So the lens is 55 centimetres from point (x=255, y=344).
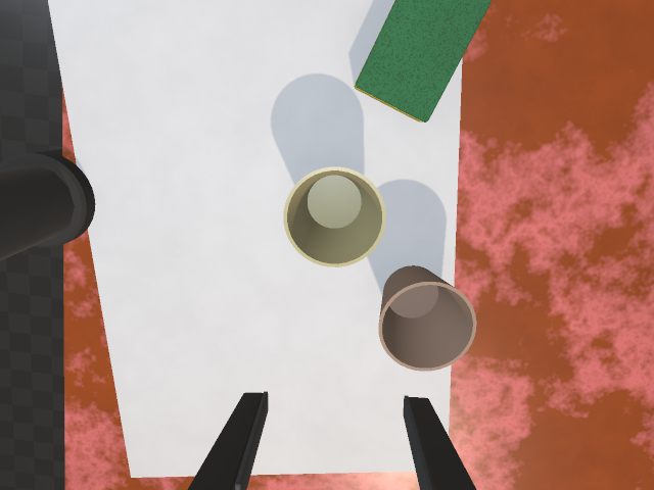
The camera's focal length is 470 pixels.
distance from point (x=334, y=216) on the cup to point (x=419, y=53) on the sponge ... 18 centimetres
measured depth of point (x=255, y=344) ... 55 centimetres
